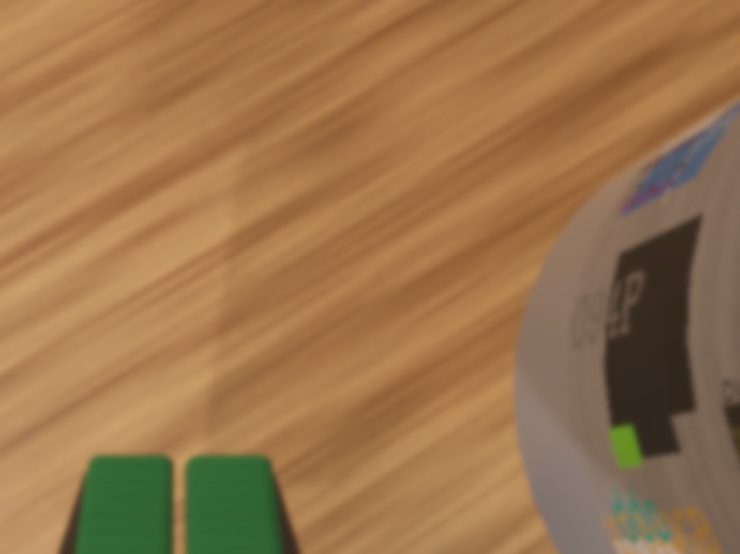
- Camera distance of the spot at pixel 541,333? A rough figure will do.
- Close to 6 inches.
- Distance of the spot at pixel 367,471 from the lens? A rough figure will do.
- Close to 6 inches.
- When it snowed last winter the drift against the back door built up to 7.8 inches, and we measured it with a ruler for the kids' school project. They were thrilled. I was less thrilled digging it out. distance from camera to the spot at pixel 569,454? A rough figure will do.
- Around 6 inches.
